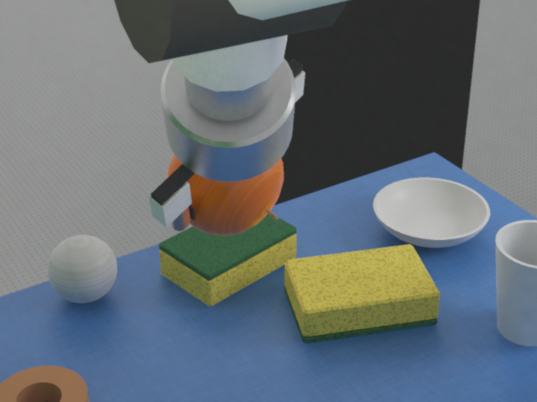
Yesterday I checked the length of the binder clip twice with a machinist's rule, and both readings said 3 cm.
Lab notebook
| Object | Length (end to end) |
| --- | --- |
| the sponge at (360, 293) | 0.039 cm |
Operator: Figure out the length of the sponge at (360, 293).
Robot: Roughly 11.9 cm. The 0.039 cm figure must have the wrong number or unit.
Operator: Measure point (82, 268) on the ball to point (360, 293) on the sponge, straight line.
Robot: 22.5 cm
